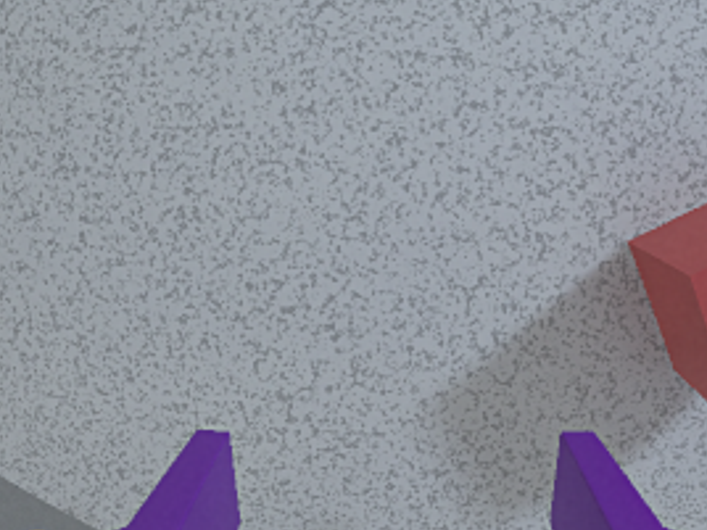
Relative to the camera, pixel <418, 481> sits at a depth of 0.17 m.
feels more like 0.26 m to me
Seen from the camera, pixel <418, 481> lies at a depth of 0.17 m.
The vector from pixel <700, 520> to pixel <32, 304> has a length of 0.21 m.
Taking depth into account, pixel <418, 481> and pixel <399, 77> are 0.11 m apart.
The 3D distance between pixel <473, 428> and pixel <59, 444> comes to 0.12 m.
